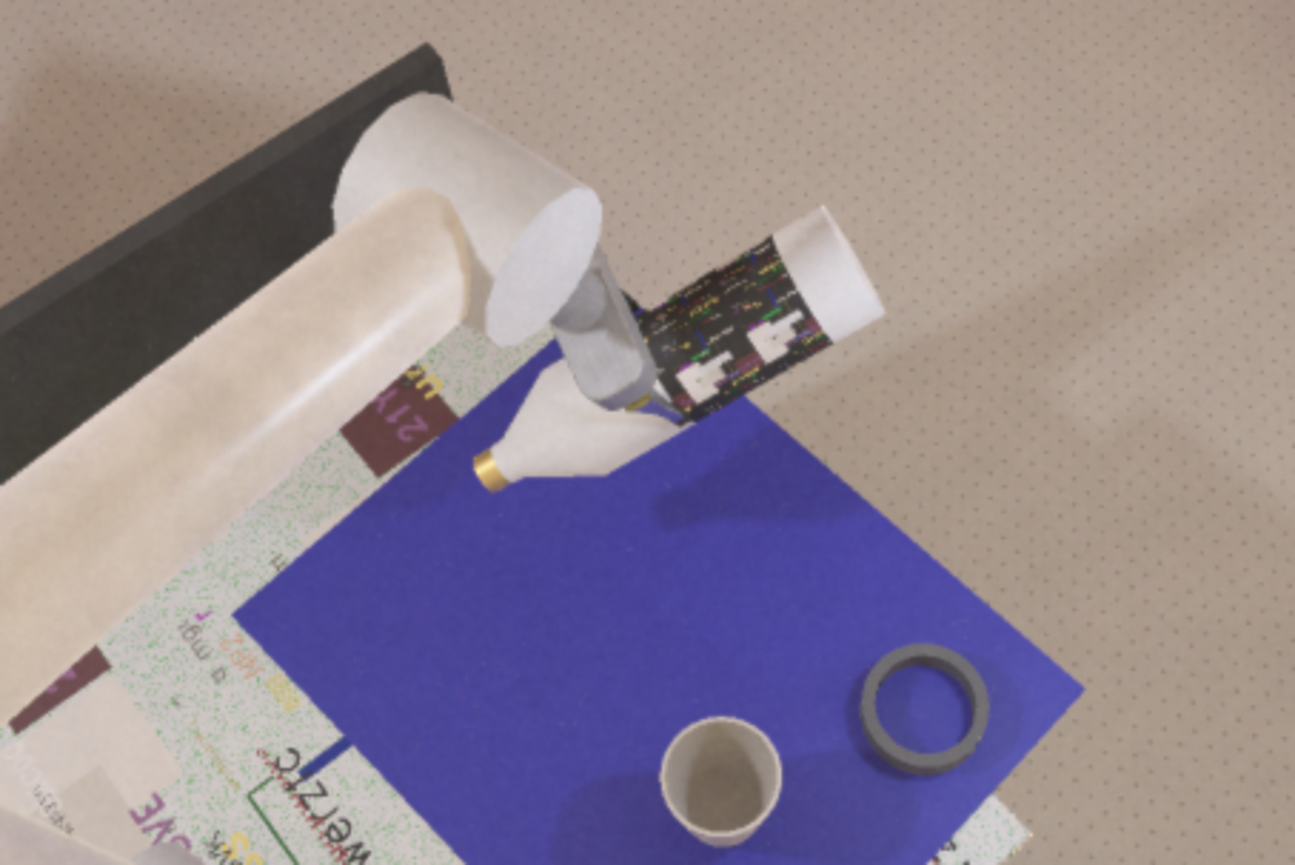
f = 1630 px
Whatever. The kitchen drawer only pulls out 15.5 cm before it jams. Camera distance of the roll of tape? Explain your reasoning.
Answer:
True size ~ 9.4 cm
Edges: (862, 707), (988, 707)
Size in pixels = 988 - 862 = 126 px
Depth = focal length * true size / size in pixels = 1630 * 9.4 / 126 = 121.6 cm
